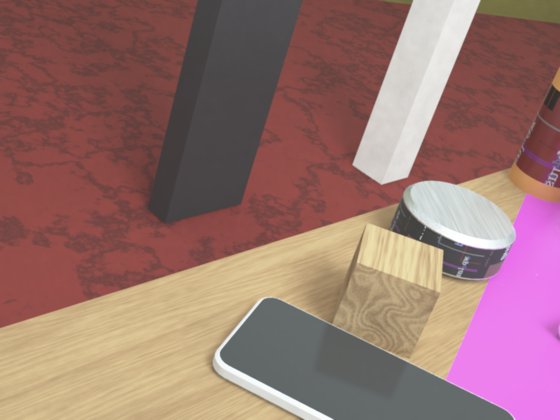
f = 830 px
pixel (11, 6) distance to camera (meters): 2.692
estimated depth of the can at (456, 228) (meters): 0.568
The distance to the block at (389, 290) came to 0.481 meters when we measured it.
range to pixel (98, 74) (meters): 2.496
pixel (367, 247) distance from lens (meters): 0.495
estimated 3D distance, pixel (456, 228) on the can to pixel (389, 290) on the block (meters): 0.123
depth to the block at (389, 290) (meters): 0.481
